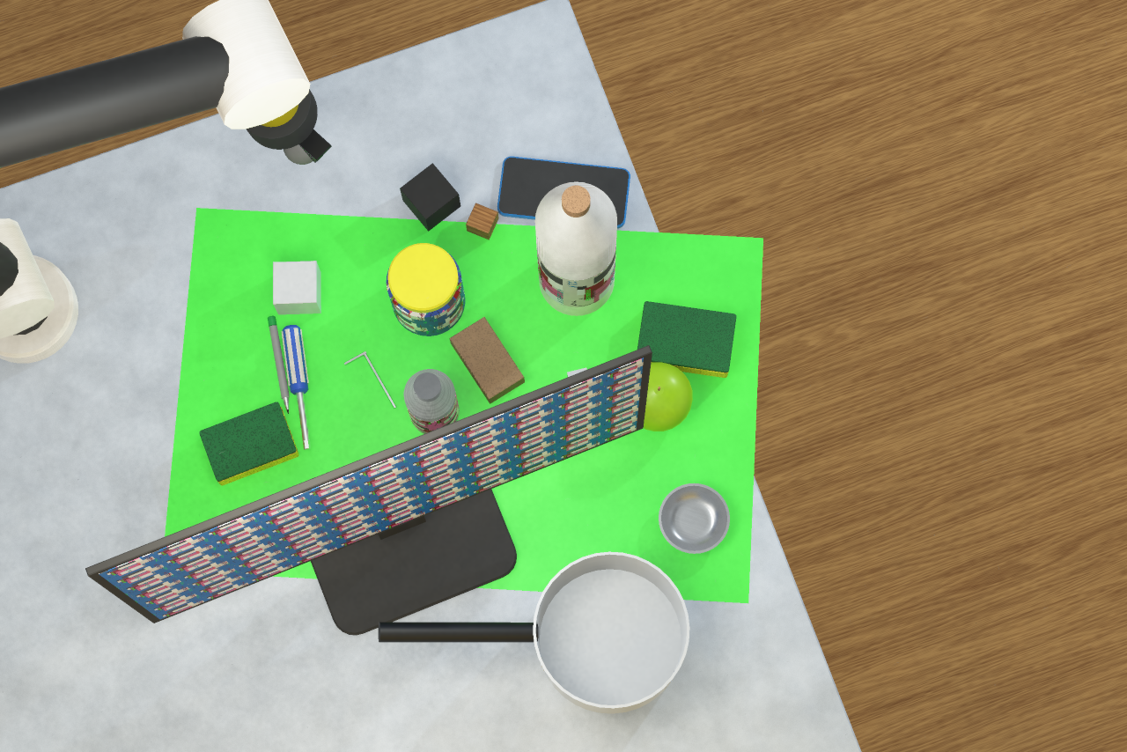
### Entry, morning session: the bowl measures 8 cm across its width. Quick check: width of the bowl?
8 cm, going by the figure you gave.

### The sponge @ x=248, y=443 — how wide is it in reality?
7 cm wide.

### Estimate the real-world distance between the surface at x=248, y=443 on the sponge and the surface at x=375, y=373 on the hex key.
It comes to 17 cm.

